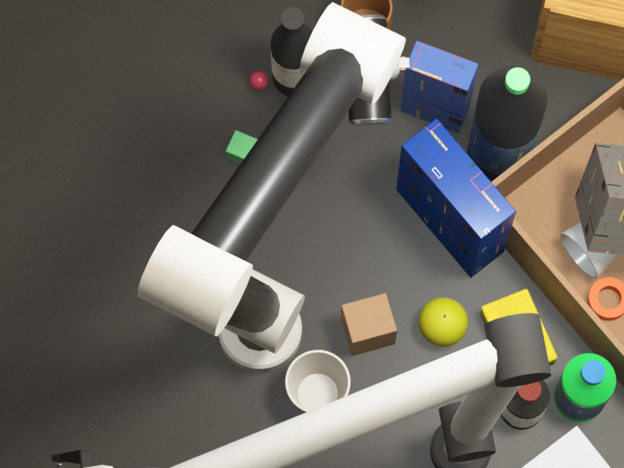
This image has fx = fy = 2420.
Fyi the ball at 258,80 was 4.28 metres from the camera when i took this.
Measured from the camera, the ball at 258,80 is 4.28 metres away.
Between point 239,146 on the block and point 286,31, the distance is 0.28 metres.
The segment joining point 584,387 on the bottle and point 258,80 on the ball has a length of 0.81 metres.
